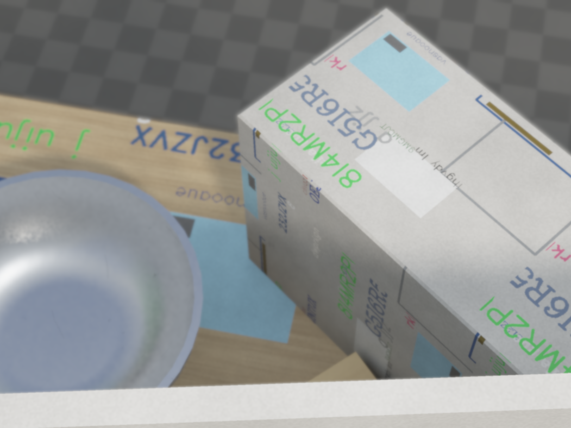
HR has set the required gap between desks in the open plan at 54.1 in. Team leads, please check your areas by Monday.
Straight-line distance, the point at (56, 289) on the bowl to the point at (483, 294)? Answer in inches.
I'd say 7 in.
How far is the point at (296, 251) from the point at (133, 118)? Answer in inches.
About 4.7 in.
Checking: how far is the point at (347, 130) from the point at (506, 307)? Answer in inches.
I get 2.9 in.
